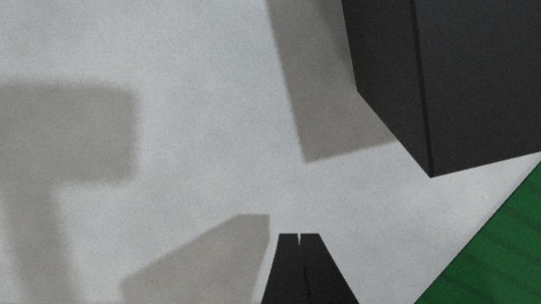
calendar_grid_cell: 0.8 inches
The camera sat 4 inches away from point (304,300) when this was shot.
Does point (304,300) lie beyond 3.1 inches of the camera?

Yes

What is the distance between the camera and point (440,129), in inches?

3.7 inches

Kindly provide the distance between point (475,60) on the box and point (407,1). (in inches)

0.7 inches

